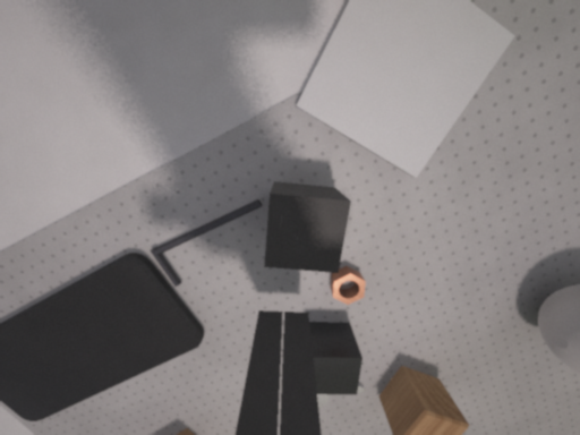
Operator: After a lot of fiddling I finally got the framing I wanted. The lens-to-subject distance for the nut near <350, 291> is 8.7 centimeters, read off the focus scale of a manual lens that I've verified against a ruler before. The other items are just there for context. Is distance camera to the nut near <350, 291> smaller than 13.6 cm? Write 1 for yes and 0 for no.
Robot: 1
